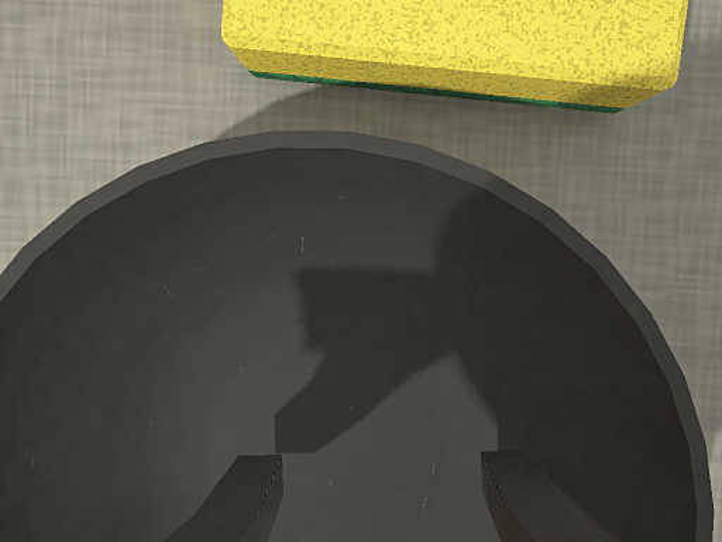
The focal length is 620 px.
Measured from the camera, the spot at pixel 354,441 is 6 inches away.
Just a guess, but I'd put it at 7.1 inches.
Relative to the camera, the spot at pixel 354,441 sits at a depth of 6 inches.
